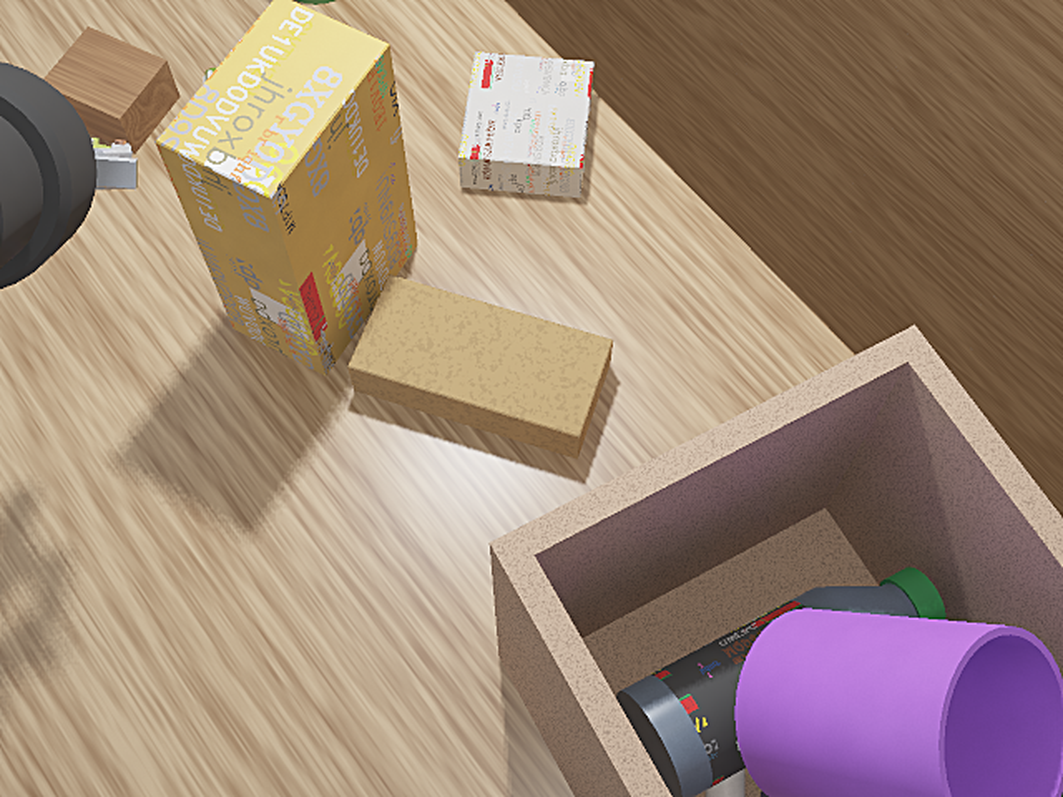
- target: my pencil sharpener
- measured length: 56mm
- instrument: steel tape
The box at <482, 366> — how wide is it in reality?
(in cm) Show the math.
Distance ≈ 70.6 cm
Edge pixels: (461, 422), (497, 306)
Apparent span = √((497 - 461)² + (422 - 306)²) = 121 px
Focal length ≈ 1310 px
Actual span = distance · apparent span / focal length = 70.6 · 121 / 1310 = 6.5 cm
